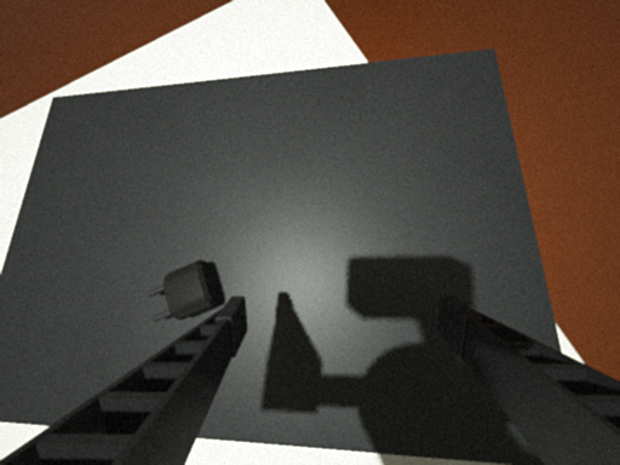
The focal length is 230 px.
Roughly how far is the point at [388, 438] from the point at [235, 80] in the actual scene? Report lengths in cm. The direct distance between the point at [388, 438] and the point at [235, 80] works out to 31.6 centimetres.
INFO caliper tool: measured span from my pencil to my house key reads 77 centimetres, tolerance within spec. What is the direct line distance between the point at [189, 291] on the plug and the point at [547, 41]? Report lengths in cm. The vector from the point at [189, 291] on the plug to the point at [547, 41] has a length of 172.4 centimetres.
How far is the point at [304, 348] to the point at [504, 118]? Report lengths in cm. Between the point at [304, 348] and the point at [504, 118], the distance is 23.6 centimetres.
